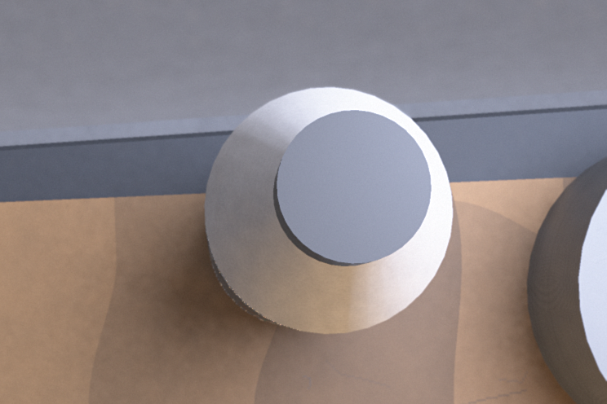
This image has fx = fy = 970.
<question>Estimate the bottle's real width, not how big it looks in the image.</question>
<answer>58 millimetres</answer>
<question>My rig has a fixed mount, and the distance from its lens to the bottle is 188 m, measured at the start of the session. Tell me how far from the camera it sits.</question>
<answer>About 188 millimetres, going by the photo. Is 188 m a typo?</answer>
